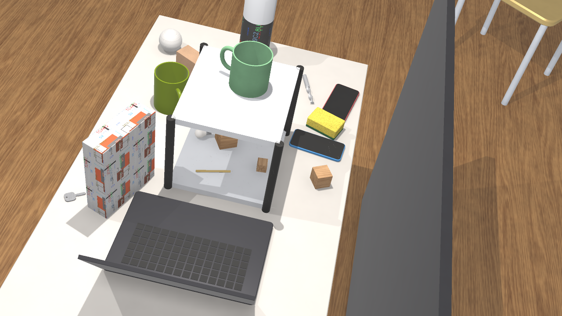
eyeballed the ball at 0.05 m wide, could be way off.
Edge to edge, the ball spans 0.06 m.
